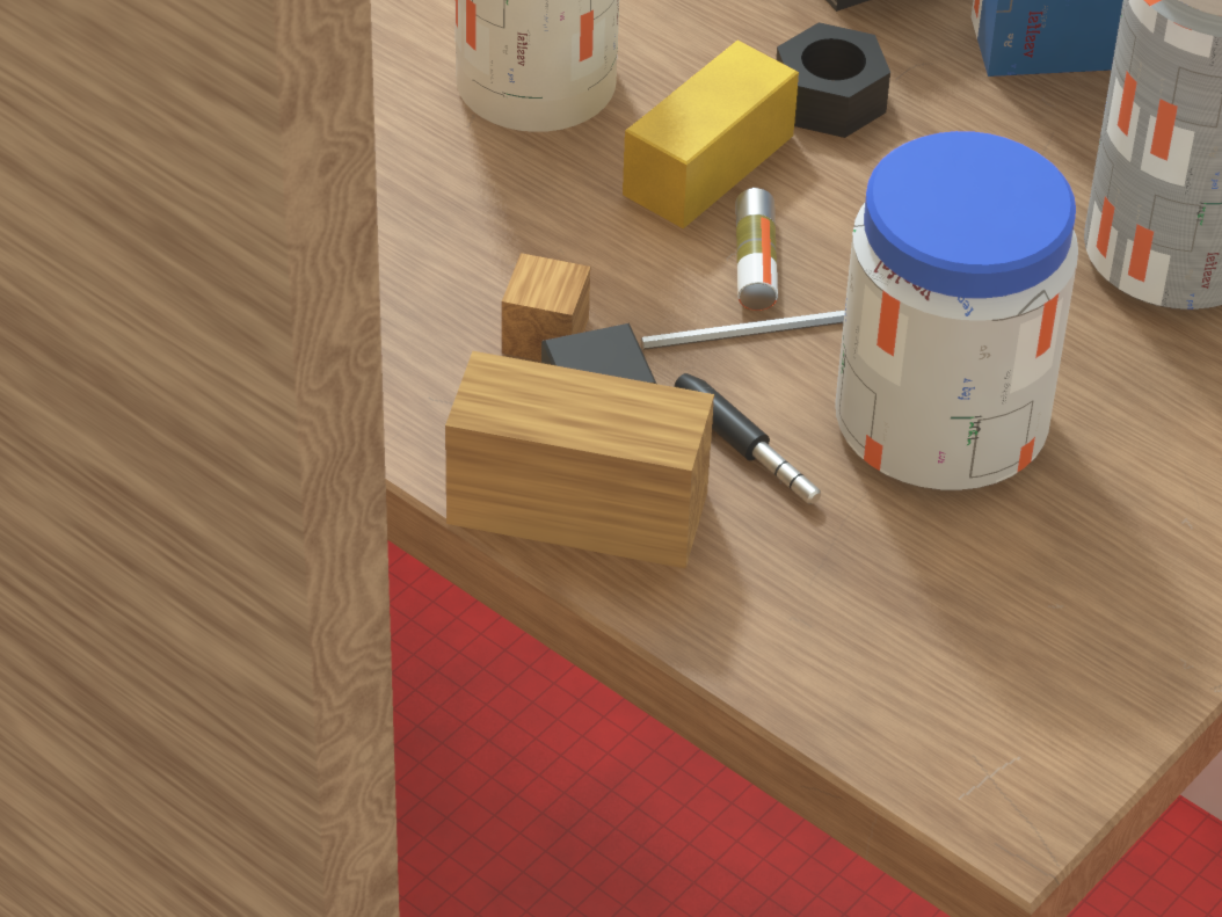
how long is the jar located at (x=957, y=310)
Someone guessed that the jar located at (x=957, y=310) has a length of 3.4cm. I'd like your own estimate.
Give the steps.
Depth ~ 116.0 cm
Edges: (934, 488), (979, 133)
Size in the image = sqrt((979 - 934)**2 + (488 - 133)**2) = 358 px
Focal length ~ 3470 px
Real size = depth * size in the image / focal length = 116.0 * 358 / 3470 = 12.0 cm
